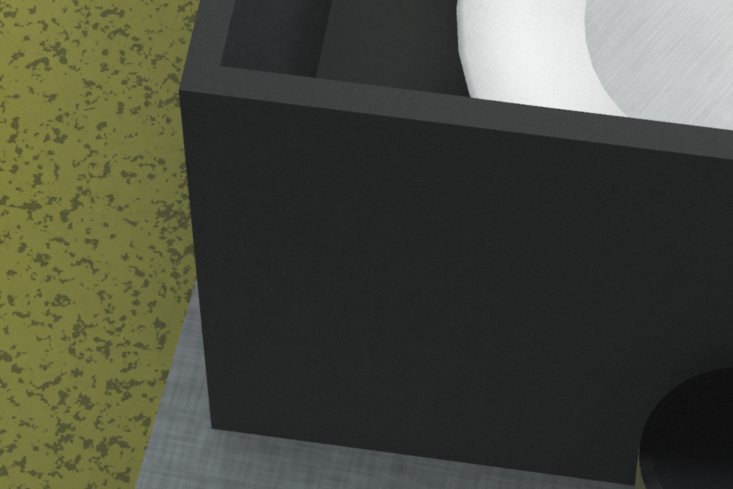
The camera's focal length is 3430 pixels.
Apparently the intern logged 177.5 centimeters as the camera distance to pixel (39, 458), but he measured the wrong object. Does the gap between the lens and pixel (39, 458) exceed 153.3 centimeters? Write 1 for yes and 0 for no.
0
